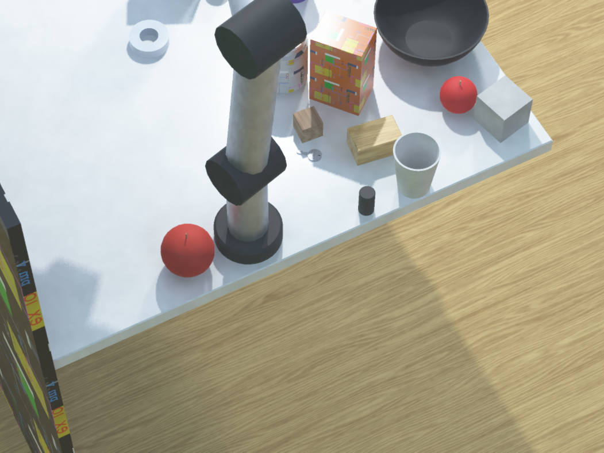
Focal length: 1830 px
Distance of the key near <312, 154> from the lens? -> 296 cm
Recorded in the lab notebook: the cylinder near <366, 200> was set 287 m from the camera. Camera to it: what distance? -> That 287 m doesn't fit this picture. I'd estimate 287 cm.
